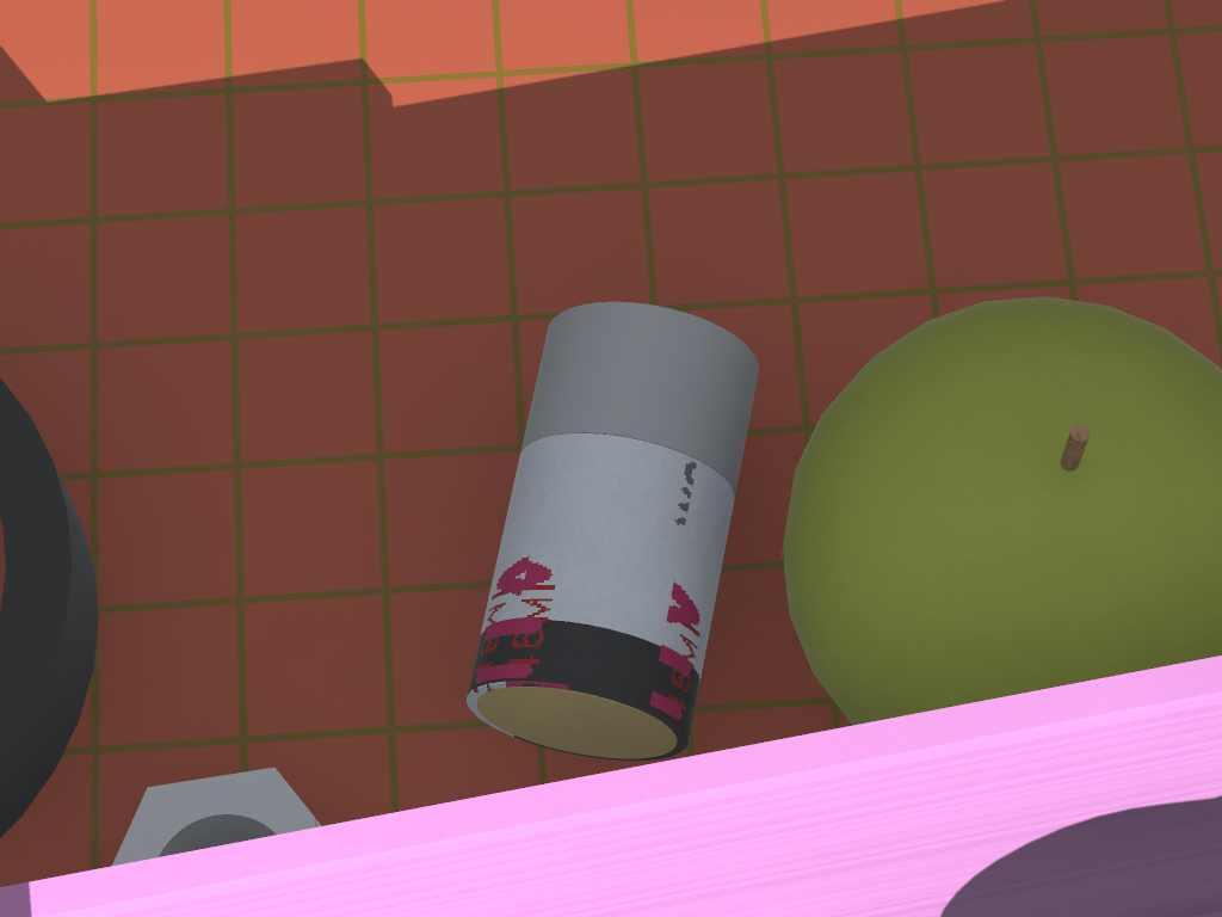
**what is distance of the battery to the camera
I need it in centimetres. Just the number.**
42.9

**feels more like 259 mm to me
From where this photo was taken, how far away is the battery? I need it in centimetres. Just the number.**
42.9

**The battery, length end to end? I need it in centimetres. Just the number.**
6.8

